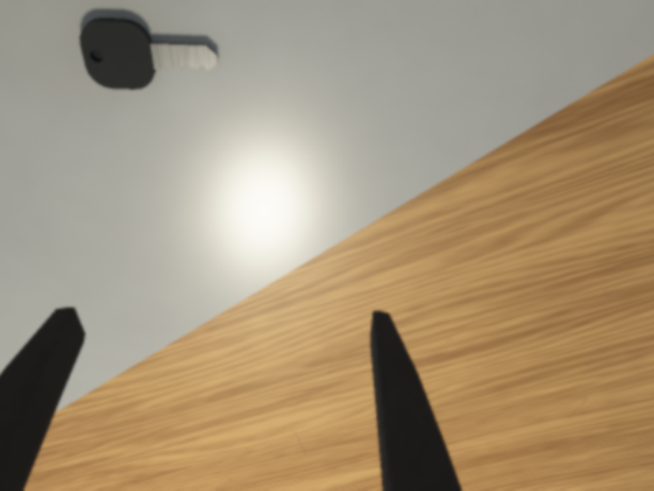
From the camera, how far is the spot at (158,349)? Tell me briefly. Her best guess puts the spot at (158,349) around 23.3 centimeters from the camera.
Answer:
About 26.7 centimeters.
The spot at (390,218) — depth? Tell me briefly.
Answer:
21.9 centimeters, roughly.
